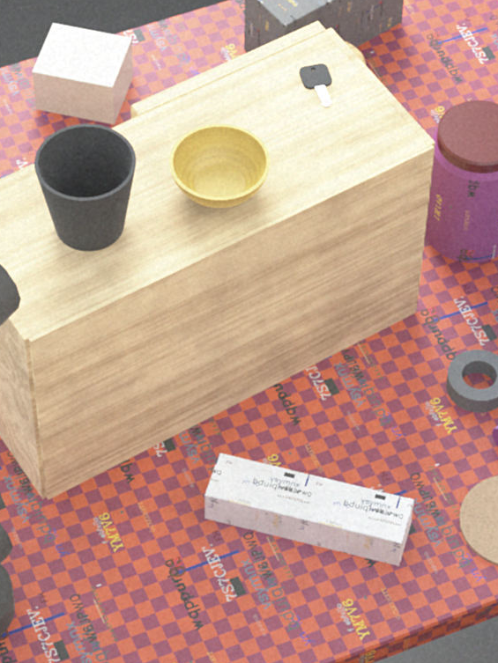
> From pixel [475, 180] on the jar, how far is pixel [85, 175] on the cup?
0.39 m
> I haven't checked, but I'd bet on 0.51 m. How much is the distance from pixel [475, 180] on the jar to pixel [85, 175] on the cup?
0.39 m
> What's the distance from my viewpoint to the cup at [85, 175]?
1.92 m
